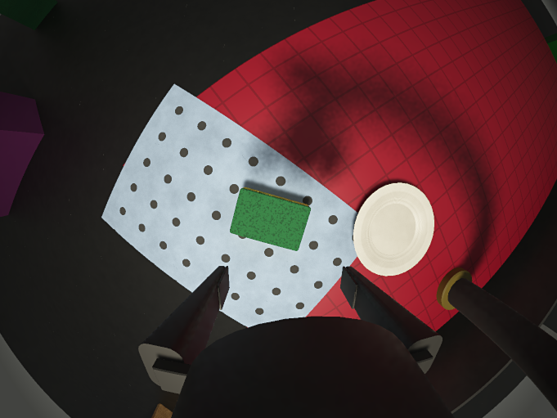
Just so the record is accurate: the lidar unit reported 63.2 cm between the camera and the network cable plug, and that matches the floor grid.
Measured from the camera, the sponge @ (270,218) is 31.2 cm away.
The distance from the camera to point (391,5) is 28.7 cm.
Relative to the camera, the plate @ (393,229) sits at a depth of 34.4 cm.
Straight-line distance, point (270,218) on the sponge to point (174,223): 15.9 cm.
